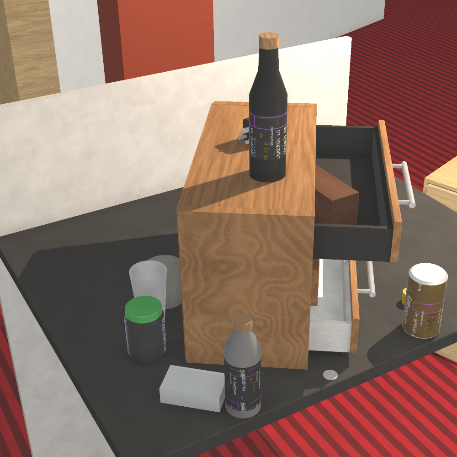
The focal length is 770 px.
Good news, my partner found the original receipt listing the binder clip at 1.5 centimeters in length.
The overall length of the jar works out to 11.2 centimeters.
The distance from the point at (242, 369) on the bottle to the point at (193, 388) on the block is 11.1 centimeters.
